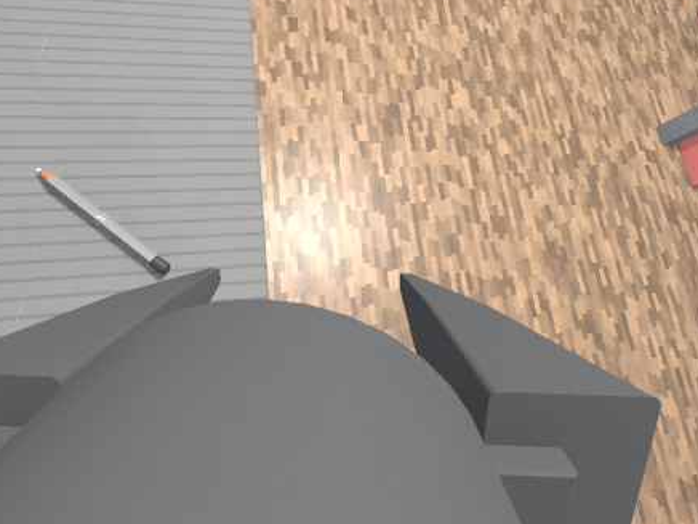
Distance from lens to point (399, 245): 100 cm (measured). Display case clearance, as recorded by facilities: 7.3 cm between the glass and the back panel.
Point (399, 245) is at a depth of 100 cm.
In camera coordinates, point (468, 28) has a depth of 119.6 cm.
